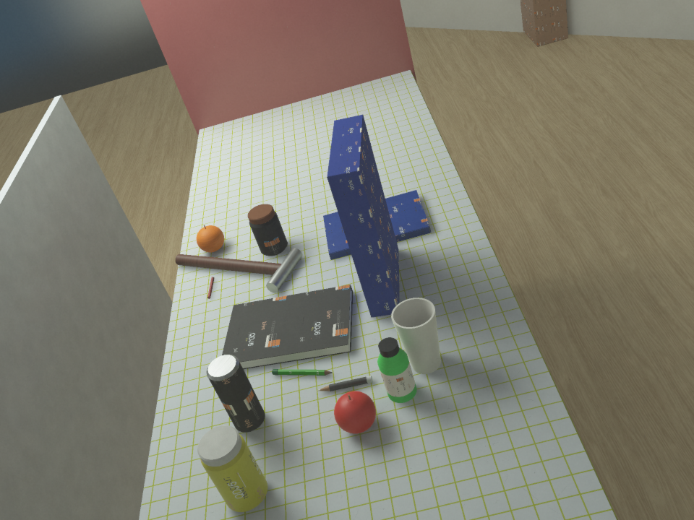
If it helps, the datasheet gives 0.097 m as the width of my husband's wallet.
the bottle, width Something like 0.046 m.
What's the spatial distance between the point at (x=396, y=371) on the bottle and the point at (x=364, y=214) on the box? ~0.258 m
